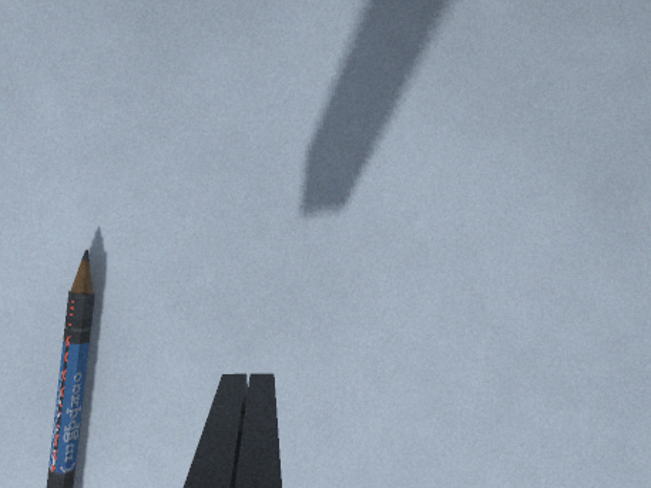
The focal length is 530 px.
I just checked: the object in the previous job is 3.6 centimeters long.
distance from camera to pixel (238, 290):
15.2 centimeters
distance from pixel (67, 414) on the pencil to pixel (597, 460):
15.4 centimeters
